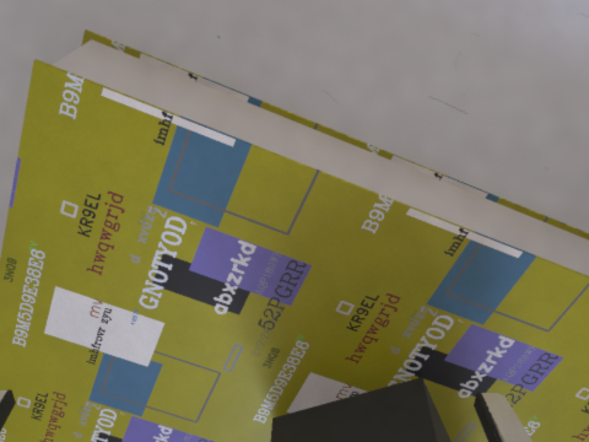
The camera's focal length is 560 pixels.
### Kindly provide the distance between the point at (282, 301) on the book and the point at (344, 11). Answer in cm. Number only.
6.9

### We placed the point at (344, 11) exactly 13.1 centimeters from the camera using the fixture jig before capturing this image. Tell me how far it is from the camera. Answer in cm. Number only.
13.1

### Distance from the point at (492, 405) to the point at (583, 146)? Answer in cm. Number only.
6.9

